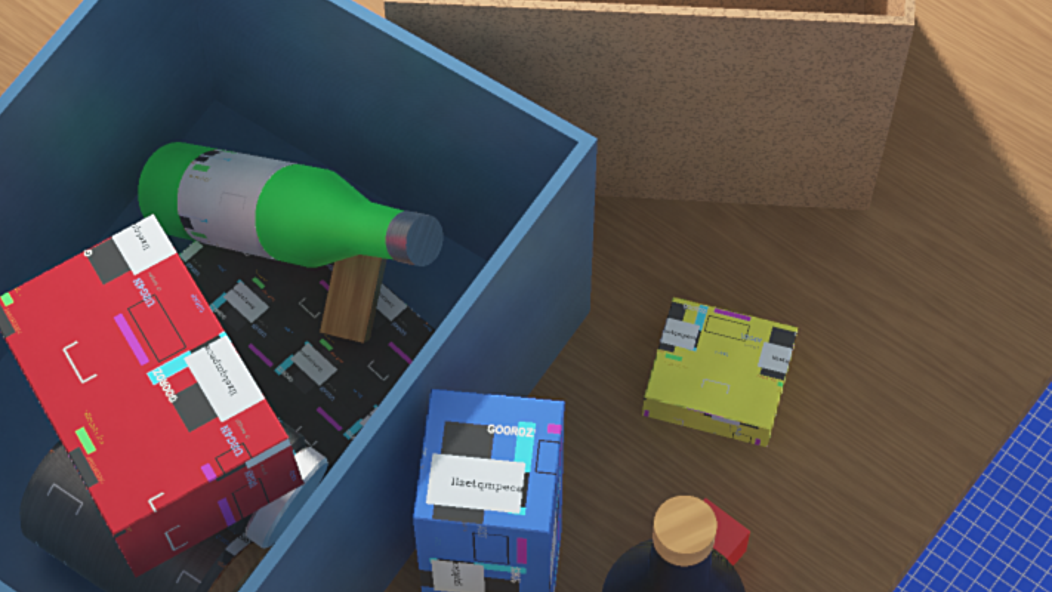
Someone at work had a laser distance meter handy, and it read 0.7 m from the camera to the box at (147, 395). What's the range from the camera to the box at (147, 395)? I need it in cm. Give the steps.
Distance ≈ 70.0 cm (your figure)
Answer: 70.0 cm
